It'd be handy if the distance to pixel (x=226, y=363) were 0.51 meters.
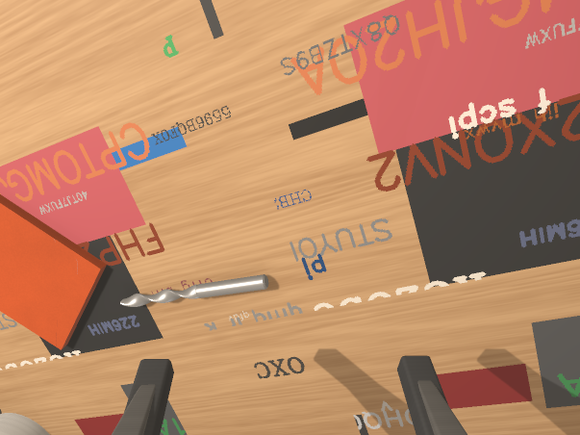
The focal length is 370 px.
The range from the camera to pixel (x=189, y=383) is 0.186 meters.
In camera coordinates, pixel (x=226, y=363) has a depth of 0.177 meters.
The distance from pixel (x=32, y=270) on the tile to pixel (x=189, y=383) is 0.093 meters.
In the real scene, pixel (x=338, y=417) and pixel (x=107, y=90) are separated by 0.174 meters, point to point.
